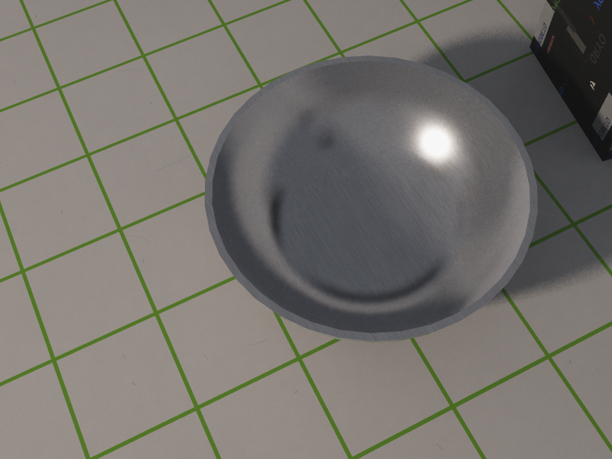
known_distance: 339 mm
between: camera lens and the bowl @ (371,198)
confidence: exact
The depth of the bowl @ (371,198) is 339 mm.
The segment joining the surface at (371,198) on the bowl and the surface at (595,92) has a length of 112 mm.
